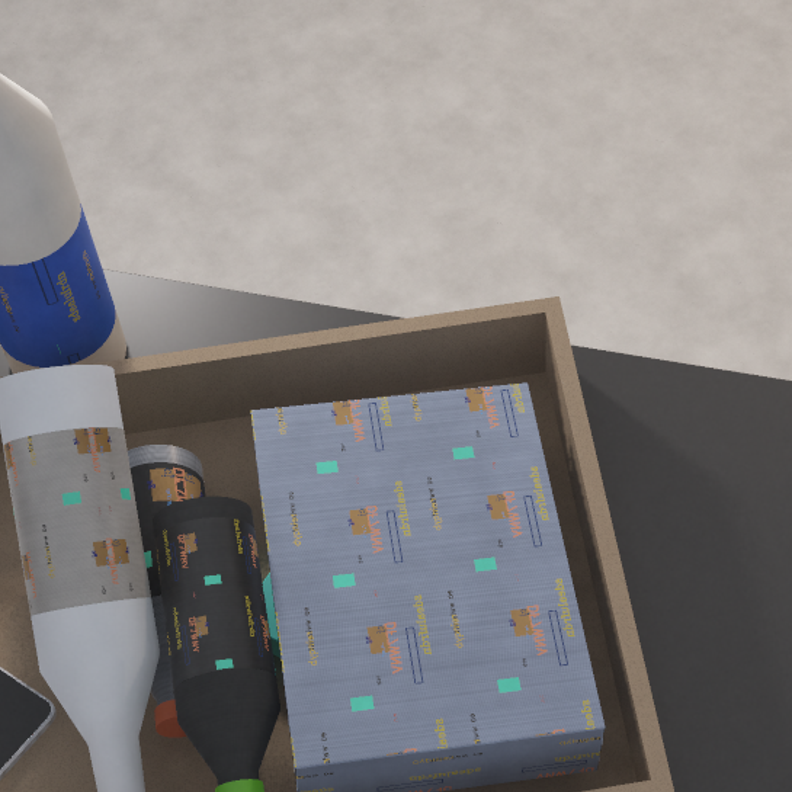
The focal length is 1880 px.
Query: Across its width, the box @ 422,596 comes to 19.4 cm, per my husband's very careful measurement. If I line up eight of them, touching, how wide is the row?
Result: 155.2 cm
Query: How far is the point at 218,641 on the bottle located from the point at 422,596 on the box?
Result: 13.6 cm
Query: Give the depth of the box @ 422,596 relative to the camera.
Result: 122.6 cm
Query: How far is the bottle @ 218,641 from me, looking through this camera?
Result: 117.8 cm
